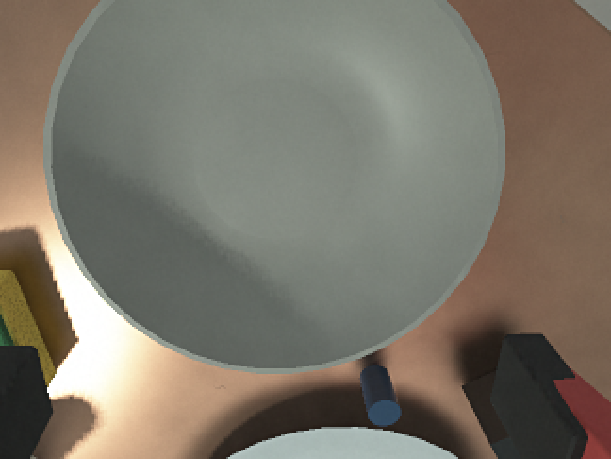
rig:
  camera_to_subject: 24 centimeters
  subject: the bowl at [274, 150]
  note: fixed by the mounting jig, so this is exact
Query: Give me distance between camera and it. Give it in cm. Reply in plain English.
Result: I'll go with the given 24 centimeters.
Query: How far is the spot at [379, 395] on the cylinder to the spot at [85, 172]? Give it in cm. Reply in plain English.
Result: I get 18 centimeters.
